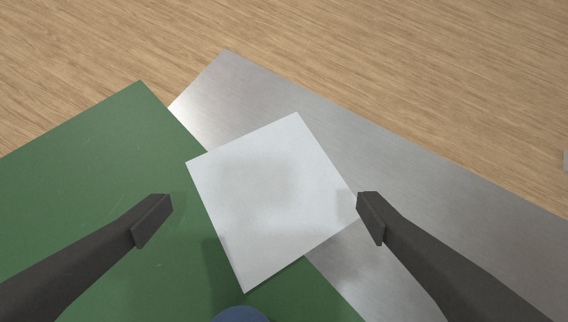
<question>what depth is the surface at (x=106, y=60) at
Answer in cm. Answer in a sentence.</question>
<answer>The scene depth at the surface at (x=106, y=60) is 92.2 cm.</answer>
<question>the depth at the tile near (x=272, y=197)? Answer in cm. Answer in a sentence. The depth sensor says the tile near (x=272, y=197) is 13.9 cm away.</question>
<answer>The depth of the tile near (x=272, y=197) is 13.9 cm.</answer>
